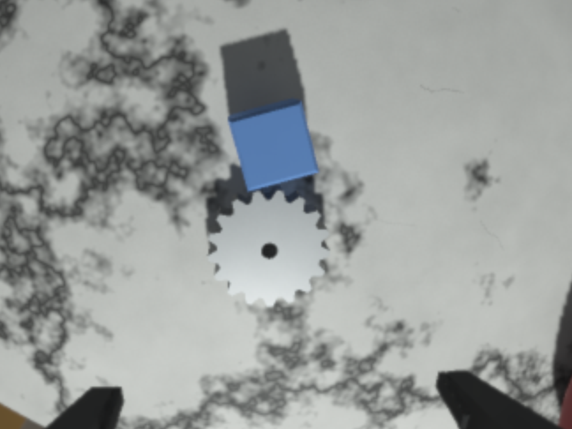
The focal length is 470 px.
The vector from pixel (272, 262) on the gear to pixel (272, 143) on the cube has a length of 54 mm.
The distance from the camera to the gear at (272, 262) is 202 mm.
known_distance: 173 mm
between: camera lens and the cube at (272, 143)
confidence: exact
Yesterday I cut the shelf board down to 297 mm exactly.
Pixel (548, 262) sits 233 mm from the camera.
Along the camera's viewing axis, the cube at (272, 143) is 173 mm out.
